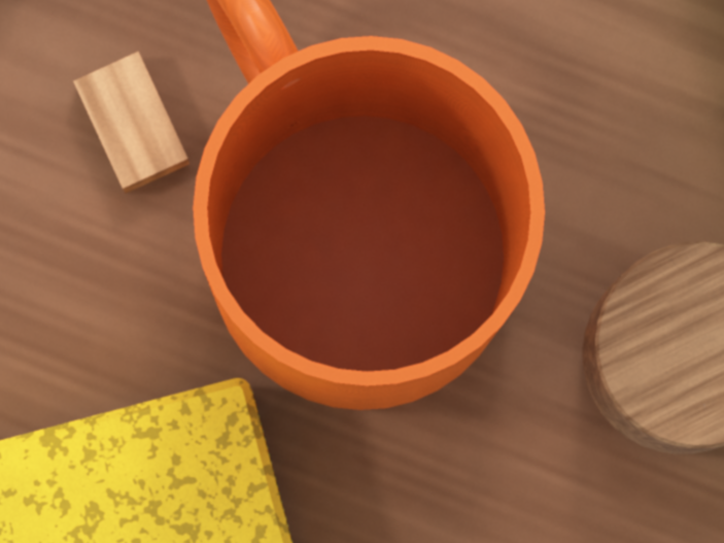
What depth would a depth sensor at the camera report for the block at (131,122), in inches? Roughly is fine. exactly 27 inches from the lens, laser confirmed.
27
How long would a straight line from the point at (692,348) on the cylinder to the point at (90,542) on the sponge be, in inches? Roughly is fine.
5
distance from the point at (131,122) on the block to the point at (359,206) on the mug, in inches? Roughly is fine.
2
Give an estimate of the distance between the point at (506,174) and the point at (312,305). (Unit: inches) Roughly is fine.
3
